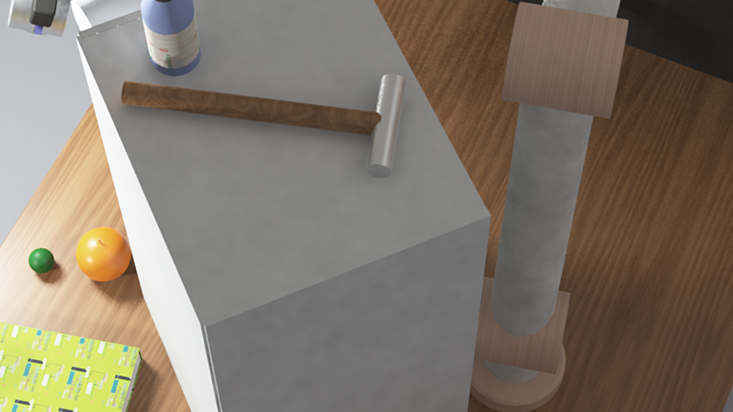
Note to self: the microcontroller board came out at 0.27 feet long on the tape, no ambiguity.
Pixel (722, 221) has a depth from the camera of 8.2 feet.
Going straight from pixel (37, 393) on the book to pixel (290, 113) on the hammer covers 2.4 feet.
